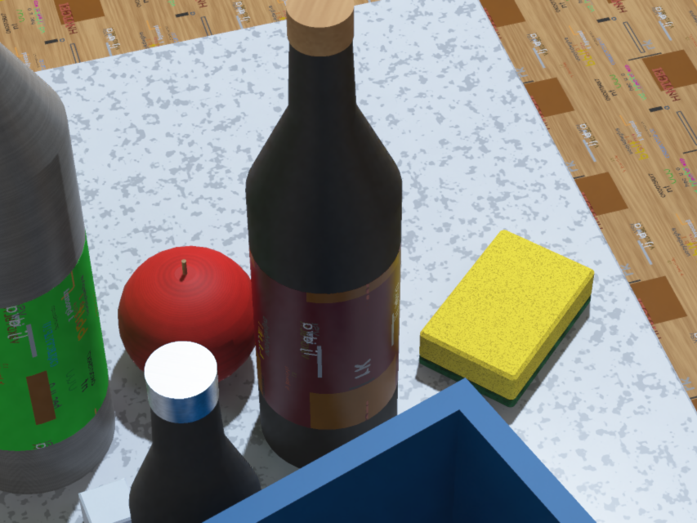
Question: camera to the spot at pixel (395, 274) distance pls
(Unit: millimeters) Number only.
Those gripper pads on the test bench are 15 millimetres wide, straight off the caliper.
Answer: 959

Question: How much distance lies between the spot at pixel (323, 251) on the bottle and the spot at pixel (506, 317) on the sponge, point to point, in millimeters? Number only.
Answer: 202

